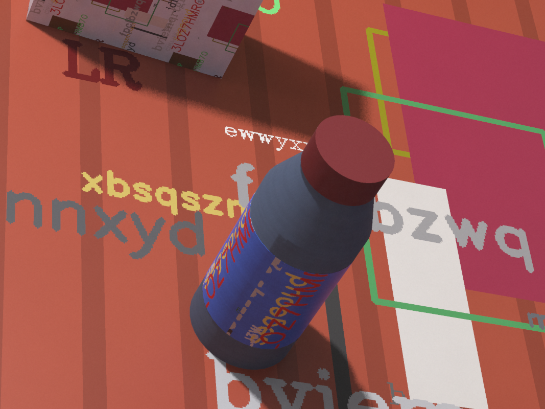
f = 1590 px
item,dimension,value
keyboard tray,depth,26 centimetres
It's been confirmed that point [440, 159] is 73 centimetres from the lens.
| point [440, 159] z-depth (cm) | 73 |
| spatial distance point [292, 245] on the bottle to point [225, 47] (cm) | 16 |
